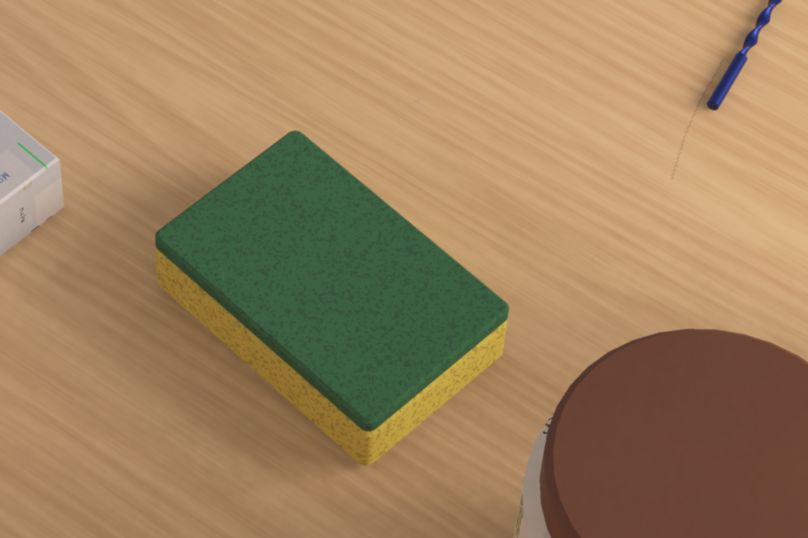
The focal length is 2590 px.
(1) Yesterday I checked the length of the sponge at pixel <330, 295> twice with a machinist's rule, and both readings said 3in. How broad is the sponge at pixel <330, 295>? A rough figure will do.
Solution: 2in wide.
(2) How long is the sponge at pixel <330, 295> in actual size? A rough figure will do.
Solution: No need to estimate: it's 3in.
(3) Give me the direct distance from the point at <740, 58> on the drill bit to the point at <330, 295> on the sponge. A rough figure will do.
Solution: Straight line: 6in.
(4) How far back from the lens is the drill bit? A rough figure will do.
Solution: Depth: 27in.
